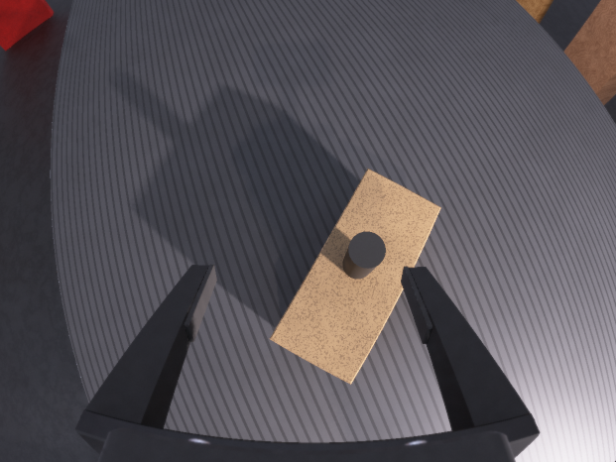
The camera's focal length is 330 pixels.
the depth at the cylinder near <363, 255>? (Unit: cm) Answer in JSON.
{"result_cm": 15.2}
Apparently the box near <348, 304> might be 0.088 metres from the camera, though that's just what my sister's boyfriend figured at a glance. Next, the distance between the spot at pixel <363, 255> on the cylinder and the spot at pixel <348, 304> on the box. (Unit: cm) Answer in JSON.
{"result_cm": 4.8}
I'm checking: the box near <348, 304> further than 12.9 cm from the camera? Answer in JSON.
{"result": true}
